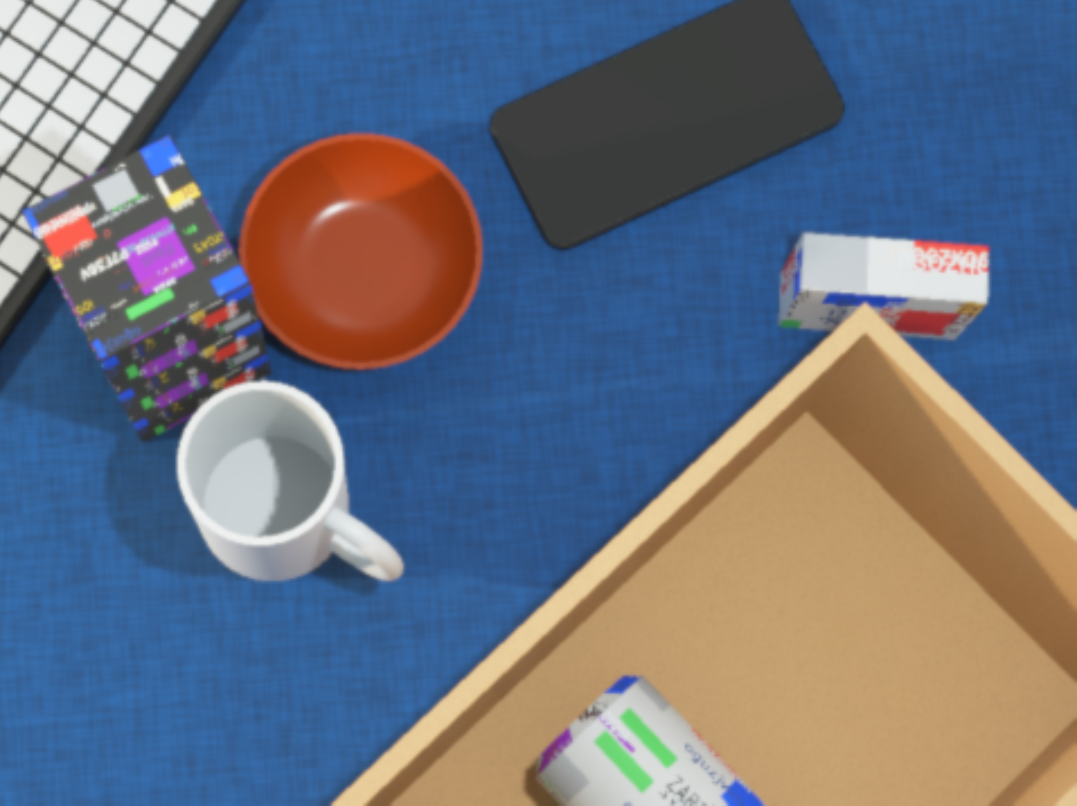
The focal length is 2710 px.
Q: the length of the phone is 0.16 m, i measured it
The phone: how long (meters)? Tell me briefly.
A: The stated value is 0.16 meters.
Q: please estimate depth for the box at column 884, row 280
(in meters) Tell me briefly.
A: The depth is 1.21 meters.
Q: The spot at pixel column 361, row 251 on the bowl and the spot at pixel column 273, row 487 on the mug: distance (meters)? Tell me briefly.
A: I get 0.12 meters.
